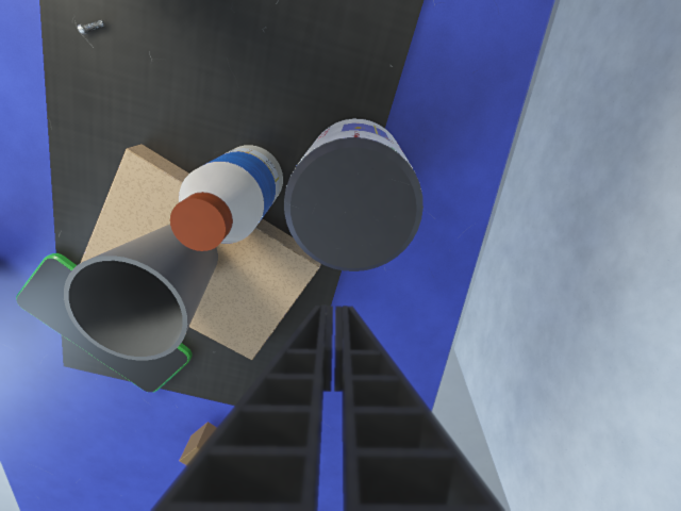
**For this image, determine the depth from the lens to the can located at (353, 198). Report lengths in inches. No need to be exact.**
8 inches

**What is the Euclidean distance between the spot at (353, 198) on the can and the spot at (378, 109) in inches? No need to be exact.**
5 inches

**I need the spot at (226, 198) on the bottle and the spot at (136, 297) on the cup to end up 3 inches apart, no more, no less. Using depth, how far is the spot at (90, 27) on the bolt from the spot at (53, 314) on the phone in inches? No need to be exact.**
10 inches

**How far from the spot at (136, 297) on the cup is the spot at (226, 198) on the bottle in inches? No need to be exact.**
5 inches

